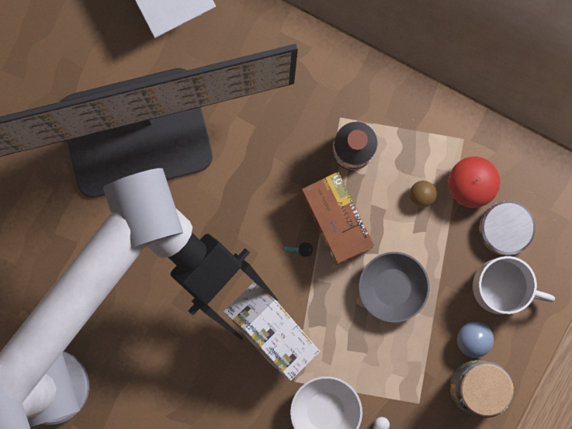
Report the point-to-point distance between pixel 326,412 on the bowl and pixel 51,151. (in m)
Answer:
0.6 metres
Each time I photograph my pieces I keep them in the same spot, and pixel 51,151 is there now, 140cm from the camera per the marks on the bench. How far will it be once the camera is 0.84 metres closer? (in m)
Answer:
0.56 metres
